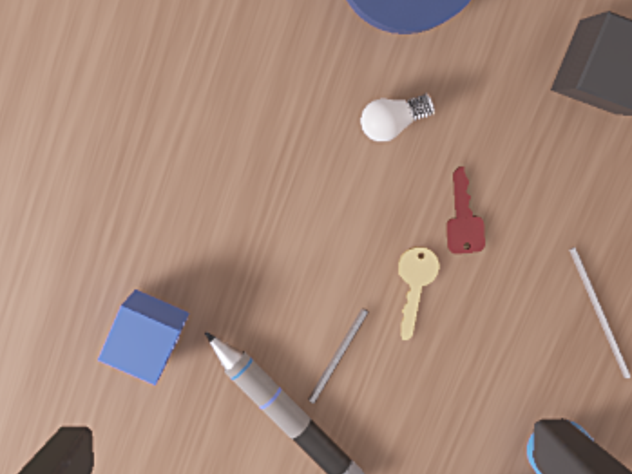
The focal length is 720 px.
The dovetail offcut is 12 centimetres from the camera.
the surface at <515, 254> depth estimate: 39.8 centimetres.
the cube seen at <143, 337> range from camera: 36.7 centimetres.
